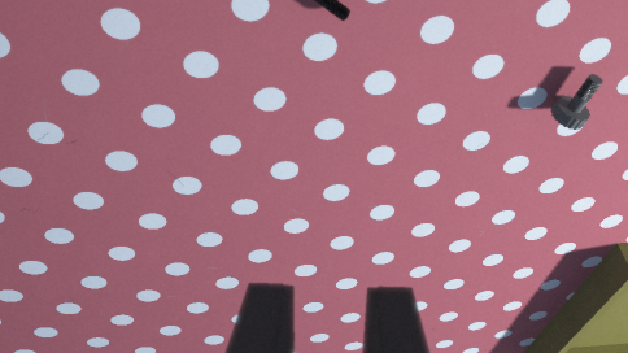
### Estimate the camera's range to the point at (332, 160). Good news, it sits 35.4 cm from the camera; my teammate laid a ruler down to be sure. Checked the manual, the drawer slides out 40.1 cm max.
35.4 cm, as you mentioned.

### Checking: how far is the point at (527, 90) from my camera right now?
32.9 cm from the camera.

